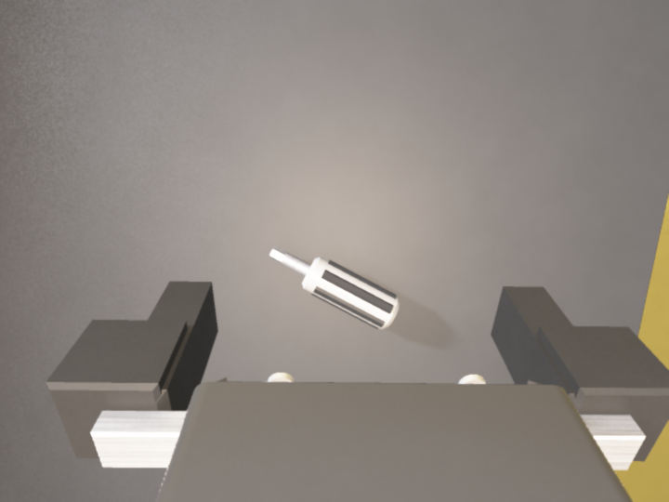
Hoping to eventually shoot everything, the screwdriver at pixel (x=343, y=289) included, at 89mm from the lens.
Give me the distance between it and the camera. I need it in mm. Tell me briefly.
The depth of the screwdriver at pixel (x=343, y=289) is 316mm.
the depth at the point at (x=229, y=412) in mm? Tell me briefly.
The camera sees the point at (x=229, y=412) at a depth of 65mm.
